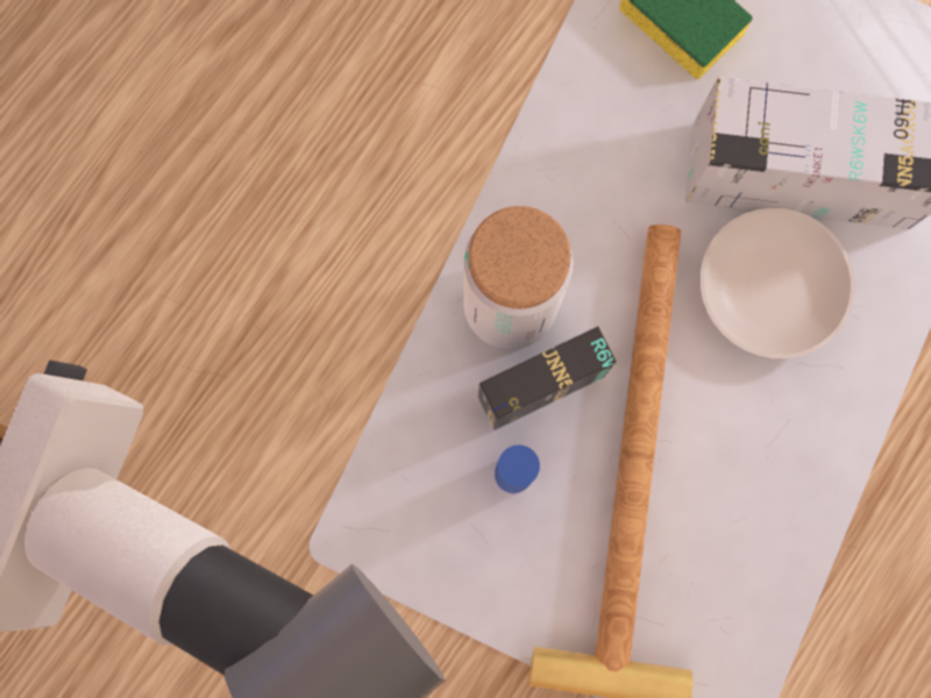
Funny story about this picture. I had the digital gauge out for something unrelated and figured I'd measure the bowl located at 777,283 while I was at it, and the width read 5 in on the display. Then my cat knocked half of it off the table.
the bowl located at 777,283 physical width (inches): 5
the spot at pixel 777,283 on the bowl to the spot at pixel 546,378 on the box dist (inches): 9
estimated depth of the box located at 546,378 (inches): 36
